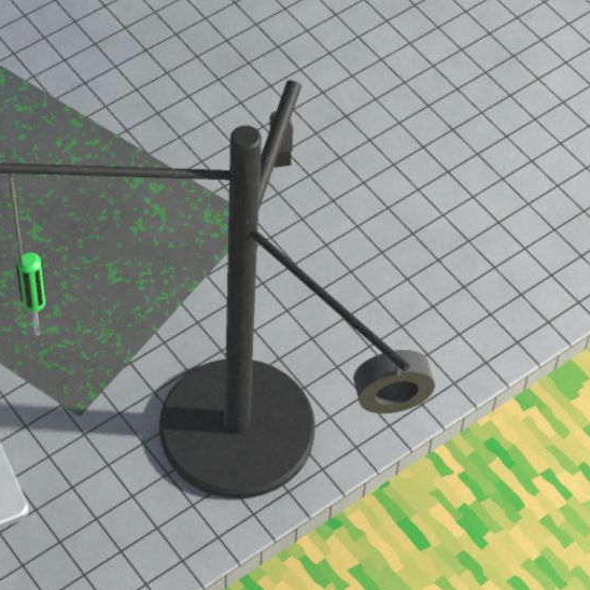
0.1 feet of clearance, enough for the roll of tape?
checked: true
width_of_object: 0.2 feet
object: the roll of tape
Nope
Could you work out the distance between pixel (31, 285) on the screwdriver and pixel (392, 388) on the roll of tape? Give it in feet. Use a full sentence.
The direct distance between pixel (31, 285) on the screwdriver and pixel (392, 388) on the roll of tape works out to 1 foot.
